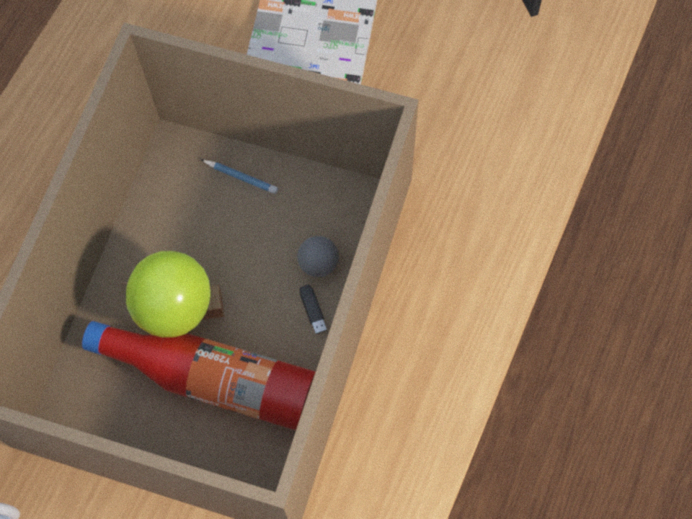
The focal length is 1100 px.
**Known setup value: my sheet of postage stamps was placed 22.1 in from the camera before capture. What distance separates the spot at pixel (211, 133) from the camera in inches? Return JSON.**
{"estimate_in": 47.9}

